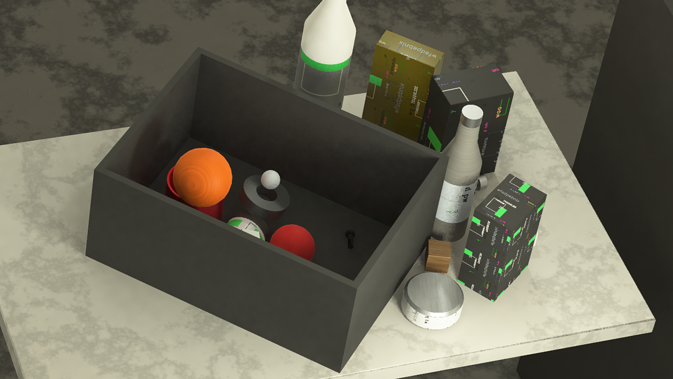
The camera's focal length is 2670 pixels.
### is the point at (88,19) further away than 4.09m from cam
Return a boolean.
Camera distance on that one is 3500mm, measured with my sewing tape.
false

